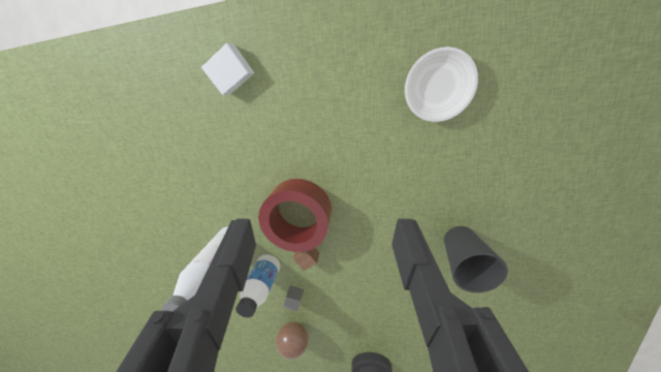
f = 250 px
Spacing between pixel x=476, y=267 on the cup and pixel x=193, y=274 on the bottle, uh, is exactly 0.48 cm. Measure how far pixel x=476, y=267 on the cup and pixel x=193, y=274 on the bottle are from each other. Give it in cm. It looks closer to 41.7 cm, so I'd double-check that 0.48 cm.
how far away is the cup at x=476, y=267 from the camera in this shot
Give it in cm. 38.2 cm.
